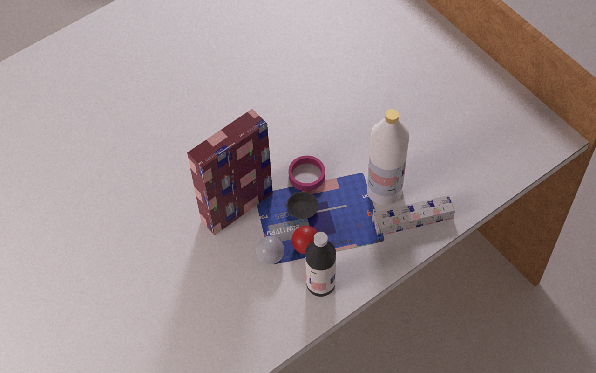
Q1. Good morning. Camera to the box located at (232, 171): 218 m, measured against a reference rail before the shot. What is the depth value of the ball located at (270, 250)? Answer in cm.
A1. Approx. 224 cm.

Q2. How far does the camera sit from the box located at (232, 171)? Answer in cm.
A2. It looks closer to 218 cm, so I'd double-check that 218 m.

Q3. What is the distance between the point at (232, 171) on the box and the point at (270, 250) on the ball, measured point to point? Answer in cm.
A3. Approx. 21 cm.

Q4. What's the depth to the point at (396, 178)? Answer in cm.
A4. Approx. 228 cm.

